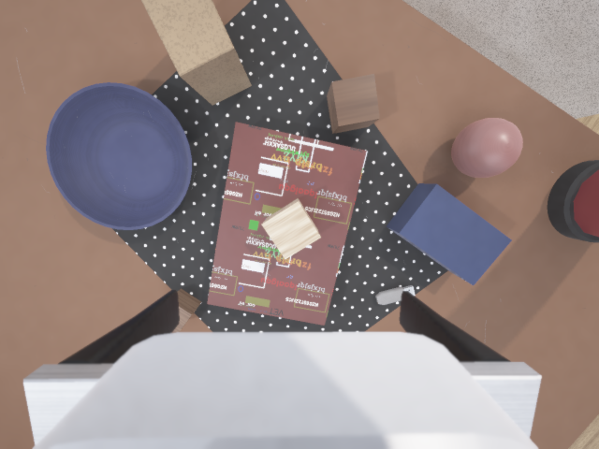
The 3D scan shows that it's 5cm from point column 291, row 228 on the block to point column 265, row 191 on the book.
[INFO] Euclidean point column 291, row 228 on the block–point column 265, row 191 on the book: 5cm
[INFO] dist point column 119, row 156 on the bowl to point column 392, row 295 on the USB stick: 31cm
